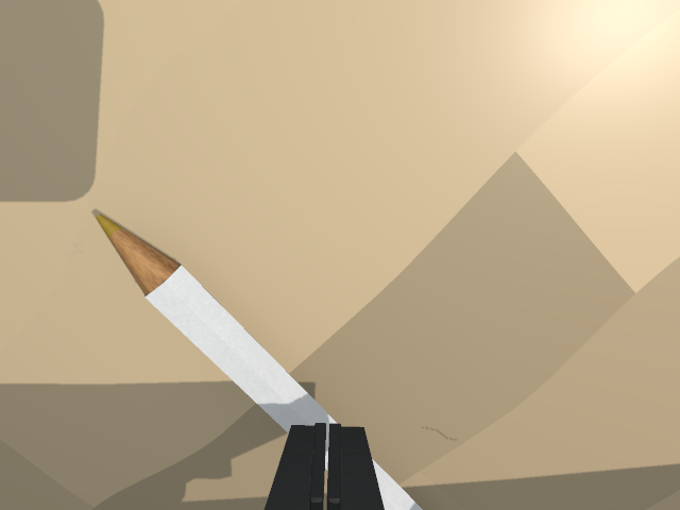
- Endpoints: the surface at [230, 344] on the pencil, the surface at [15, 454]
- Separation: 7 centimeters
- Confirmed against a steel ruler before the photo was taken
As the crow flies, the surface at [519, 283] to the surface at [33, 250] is 10 centimeters.
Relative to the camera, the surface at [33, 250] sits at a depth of 9 centimeters.
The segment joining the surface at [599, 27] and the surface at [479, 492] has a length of 11 centimeters.
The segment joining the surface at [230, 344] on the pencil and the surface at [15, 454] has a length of 7 centimeters.
